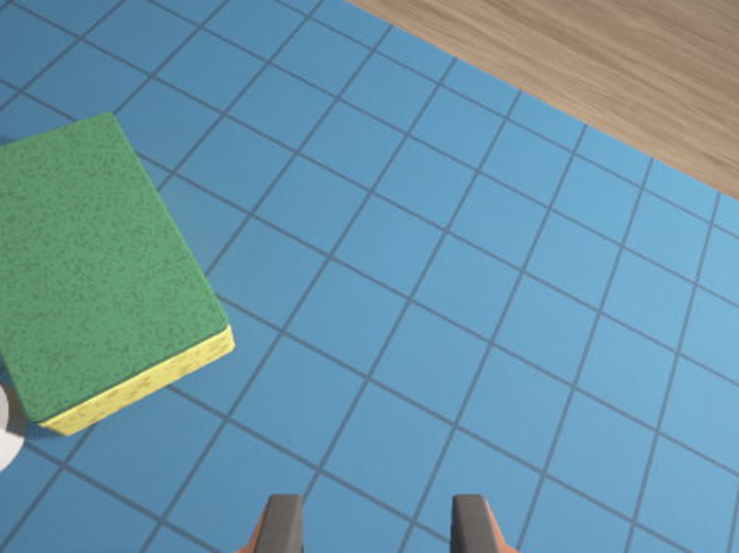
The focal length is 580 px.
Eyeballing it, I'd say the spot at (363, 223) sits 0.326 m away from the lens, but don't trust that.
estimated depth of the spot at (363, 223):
0.25 m
